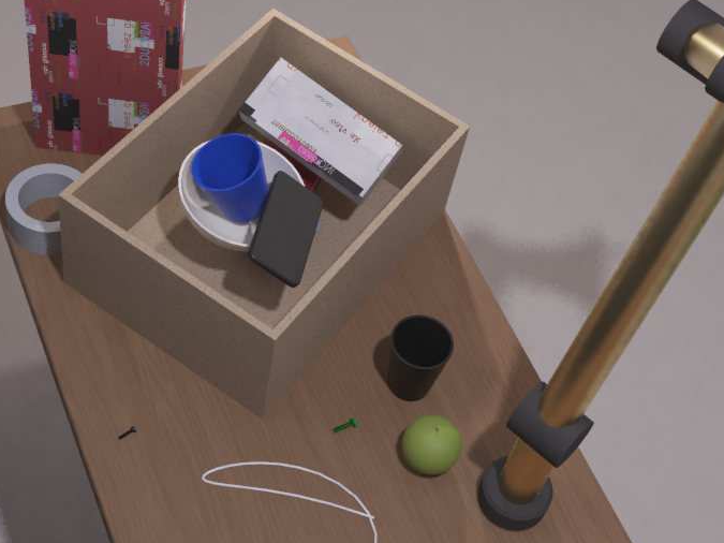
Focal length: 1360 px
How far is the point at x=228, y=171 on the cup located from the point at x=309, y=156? 9.9 cm
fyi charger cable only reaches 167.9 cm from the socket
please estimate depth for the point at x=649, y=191 280.4 cm
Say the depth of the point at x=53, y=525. 220.3 cm
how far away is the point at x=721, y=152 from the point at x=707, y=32 17.2 cm
